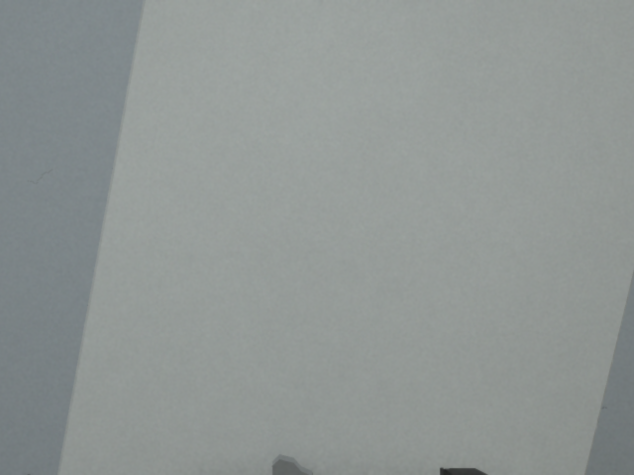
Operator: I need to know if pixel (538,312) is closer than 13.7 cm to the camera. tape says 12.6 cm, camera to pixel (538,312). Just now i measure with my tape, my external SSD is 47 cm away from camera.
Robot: Yes.
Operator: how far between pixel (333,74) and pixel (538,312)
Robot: Approximately 6.4 cm.
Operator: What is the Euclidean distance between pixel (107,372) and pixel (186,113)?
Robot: Approximately 5.7 cm.
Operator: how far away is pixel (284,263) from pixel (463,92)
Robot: Approximately 5 cm.
